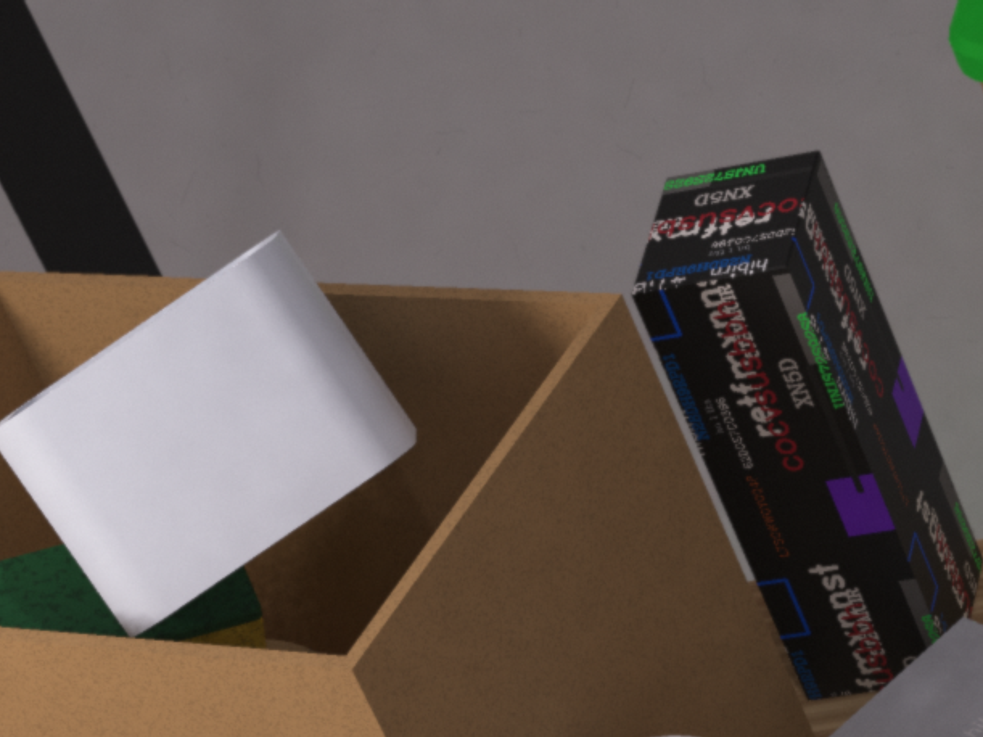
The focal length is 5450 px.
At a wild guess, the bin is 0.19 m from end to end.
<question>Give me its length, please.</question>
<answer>It's about 0.13 m long.</answer>
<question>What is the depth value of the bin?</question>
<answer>1.92 m, roughly.</answer>
